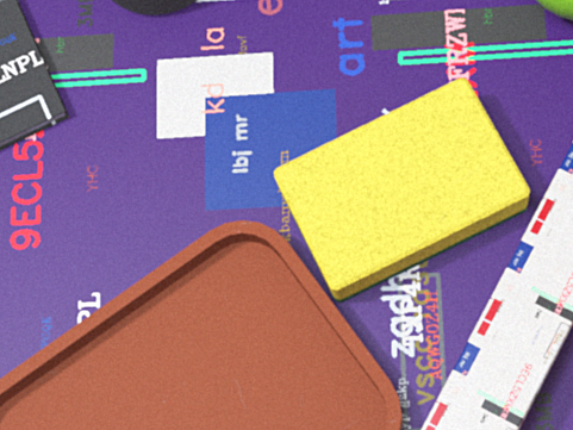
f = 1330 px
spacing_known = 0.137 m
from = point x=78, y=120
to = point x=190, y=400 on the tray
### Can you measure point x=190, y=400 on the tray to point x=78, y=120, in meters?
0.137

